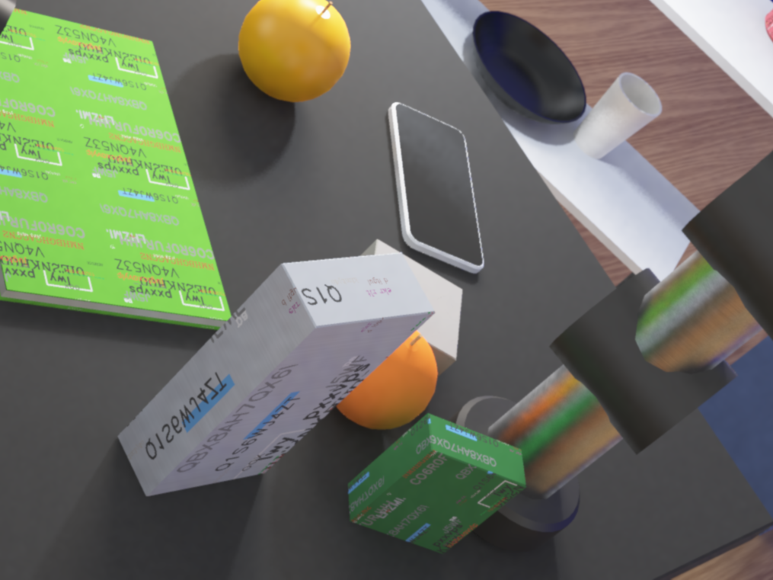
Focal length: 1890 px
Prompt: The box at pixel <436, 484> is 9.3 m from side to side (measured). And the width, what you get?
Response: It looks closer to 9.3 centimetres, so I'd double-check that 9.3 m.

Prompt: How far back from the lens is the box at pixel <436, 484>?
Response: 114.8 centimetres.

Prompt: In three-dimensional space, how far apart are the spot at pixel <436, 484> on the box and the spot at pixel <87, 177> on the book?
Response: 29.5 centimetres.

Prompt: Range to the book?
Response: 120.7 centimetres.

